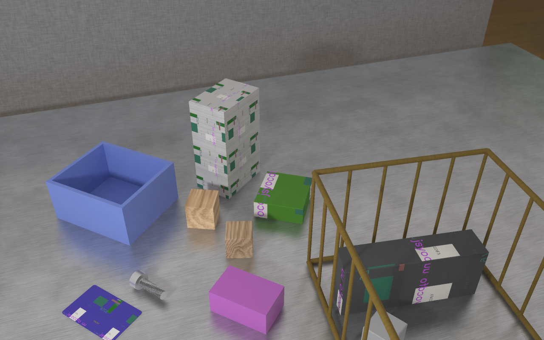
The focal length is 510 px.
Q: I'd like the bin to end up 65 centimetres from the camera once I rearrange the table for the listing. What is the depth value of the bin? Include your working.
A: Physical size ≈ 16.5 cm
Opposite edges: (62, 169), (166, 209)
Size in the image = sqrt((166 - 62)^2 + (209 - 169)^2) = 111 px
Distance = focal length * physical size / size in the image = 510 * 16.5 / 111 = 75.8 cm
